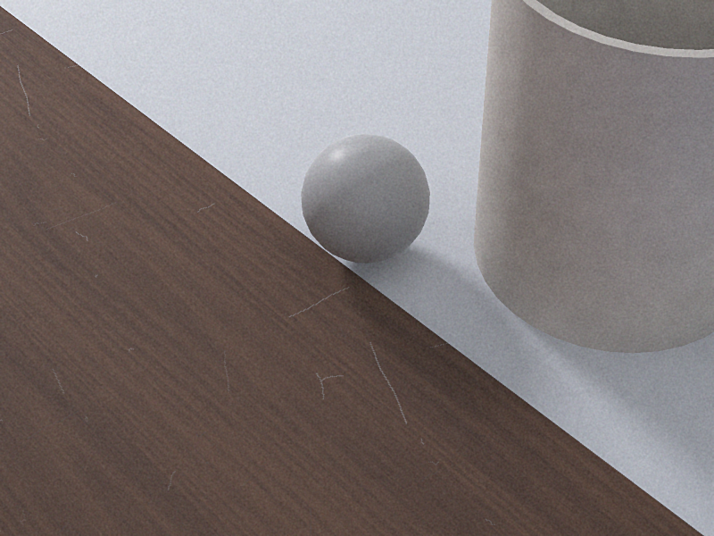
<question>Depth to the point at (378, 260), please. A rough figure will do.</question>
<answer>Its depth is about 37 centimetres.</answer>
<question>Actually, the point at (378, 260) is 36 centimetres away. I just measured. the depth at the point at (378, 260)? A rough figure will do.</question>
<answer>It's 36 centimetres away.</answer>
